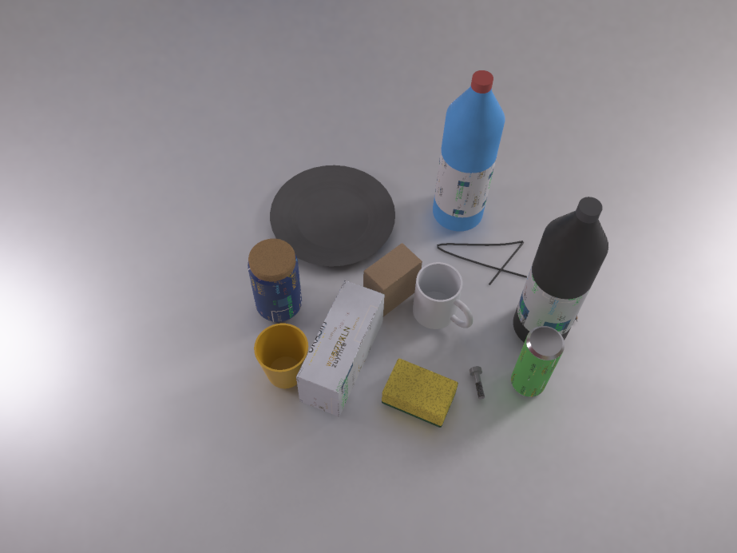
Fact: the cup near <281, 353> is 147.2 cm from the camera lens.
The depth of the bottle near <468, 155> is 144.6 cm.
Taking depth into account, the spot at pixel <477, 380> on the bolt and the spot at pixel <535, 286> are 21.1 cm apart.
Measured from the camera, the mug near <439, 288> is 155 cm away.
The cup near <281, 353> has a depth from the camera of 147.2 cm.
